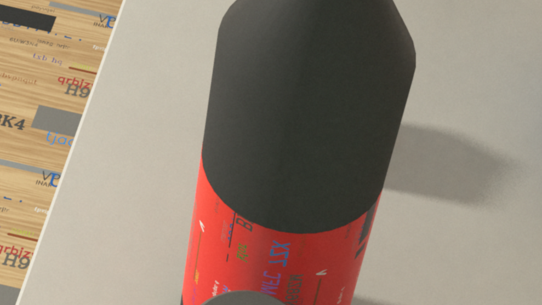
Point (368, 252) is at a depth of 97 cm.
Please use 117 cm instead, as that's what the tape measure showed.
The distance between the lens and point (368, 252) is 117 cm.
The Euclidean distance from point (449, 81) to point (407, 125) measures 6 cm.
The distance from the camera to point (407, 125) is 125 cm.
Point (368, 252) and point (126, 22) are 27 cm apart.
